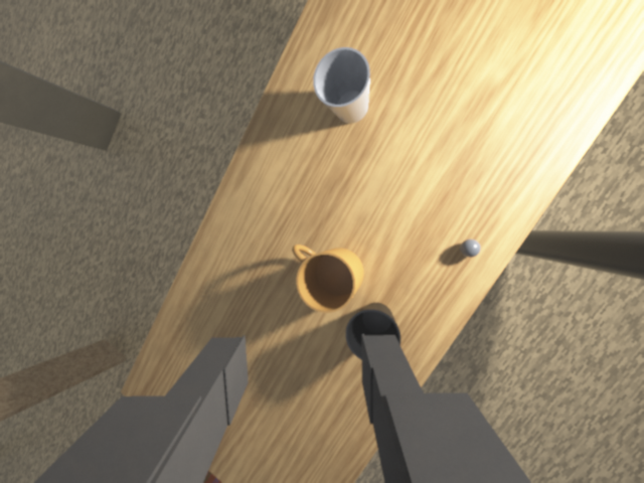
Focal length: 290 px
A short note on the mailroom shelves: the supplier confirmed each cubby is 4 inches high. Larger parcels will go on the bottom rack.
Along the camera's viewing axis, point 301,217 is 21 inches out.
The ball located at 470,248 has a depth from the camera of 17 inches.
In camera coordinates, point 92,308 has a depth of 76 inches.
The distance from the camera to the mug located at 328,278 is 20 inches.
